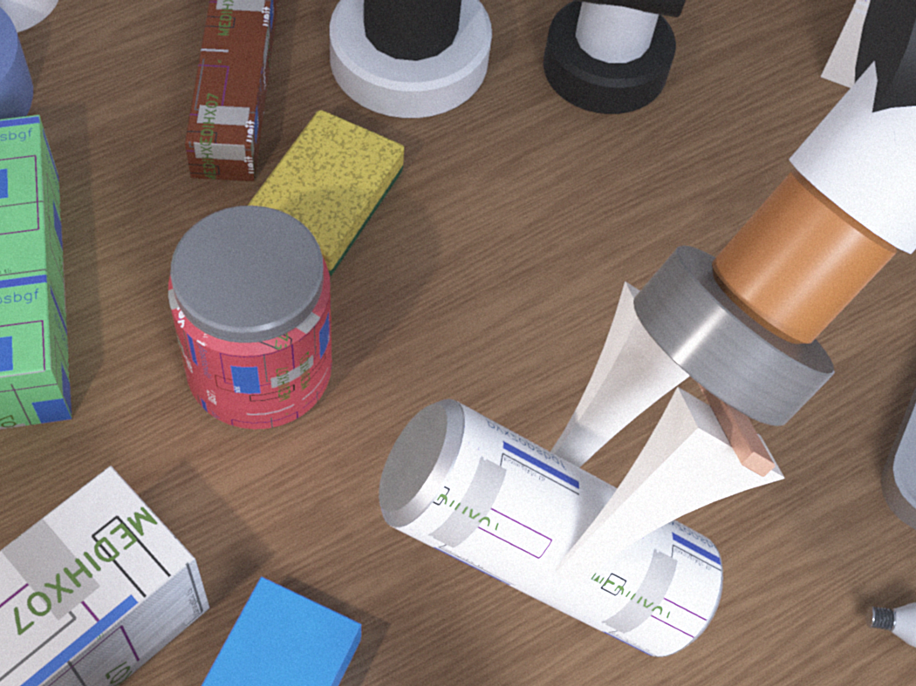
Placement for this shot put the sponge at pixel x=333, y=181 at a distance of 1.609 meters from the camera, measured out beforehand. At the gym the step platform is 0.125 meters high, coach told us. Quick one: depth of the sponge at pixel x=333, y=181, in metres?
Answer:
1.609 meters
